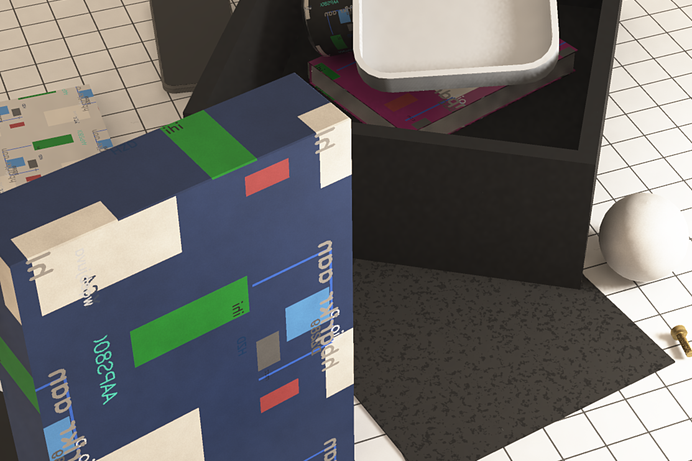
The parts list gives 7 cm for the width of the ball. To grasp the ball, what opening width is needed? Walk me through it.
Real span ≈ 7.0 cm (as stated)
So the width is 7.0 cm.
